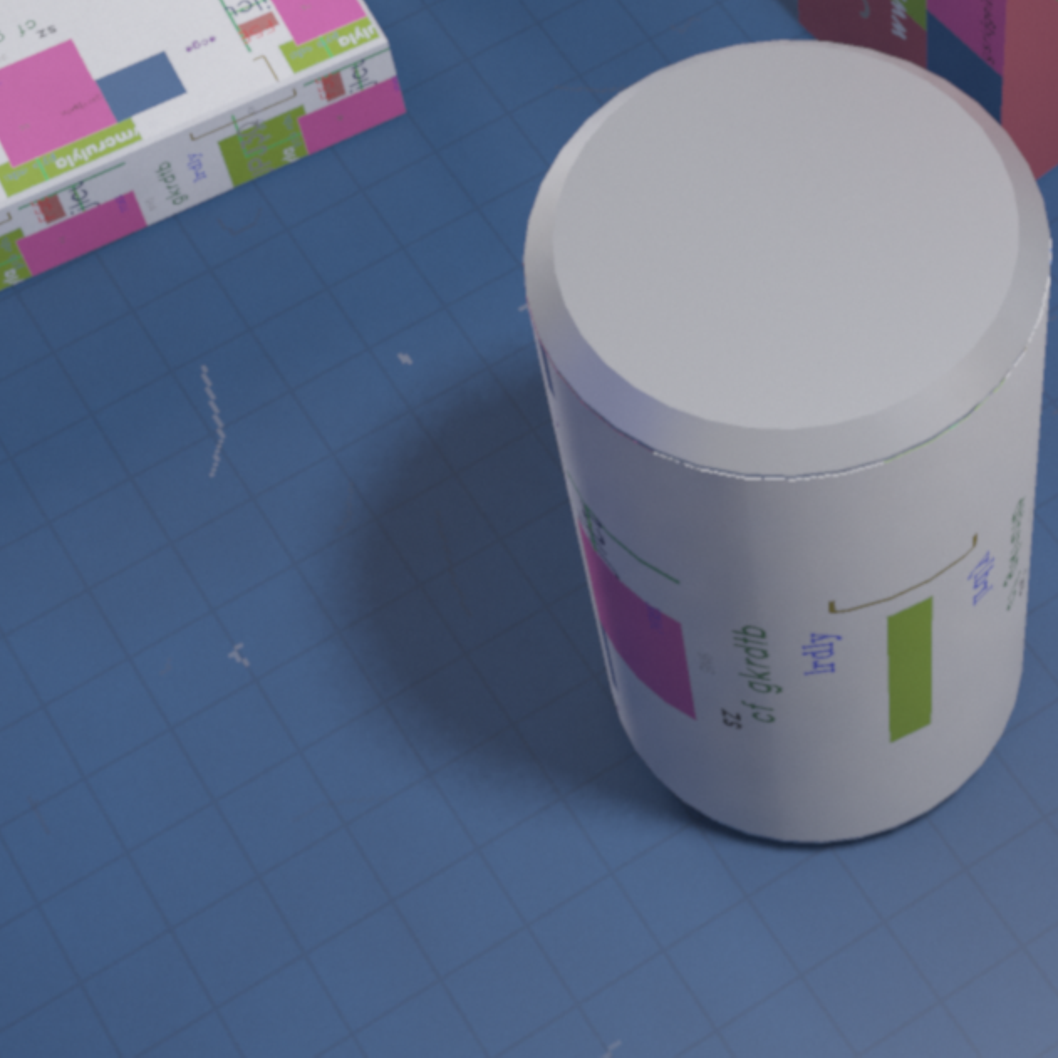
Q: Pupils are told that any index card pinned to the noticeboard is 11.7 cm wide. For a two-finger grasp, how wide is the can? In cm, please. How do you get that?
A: Distance ~ 35.8 cm
Endpoints: (559, 441), (1037, 441)
Size in pixels = 1037 - 559 = 478 px
Focal length ~ 2780 px
Physical size = distance * size in pixels / focal length = 35.8 * 478 / 2780 = 6.2 cm
